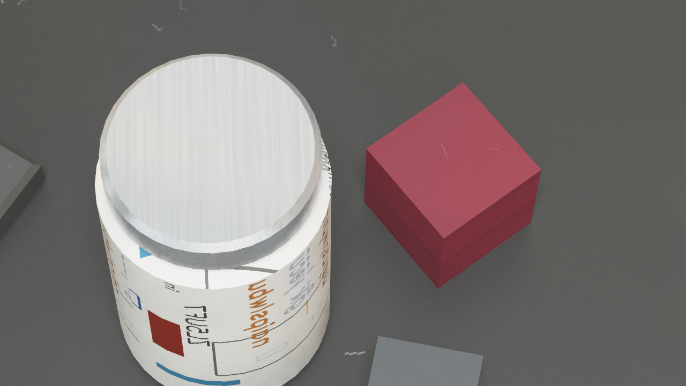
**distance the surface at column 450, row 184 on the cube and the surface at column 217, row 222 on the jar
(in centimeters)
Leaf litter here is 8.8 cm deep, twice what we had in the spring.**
11.1 cm

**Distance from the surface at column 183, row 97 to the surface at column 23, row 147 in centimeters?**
13.4 cm

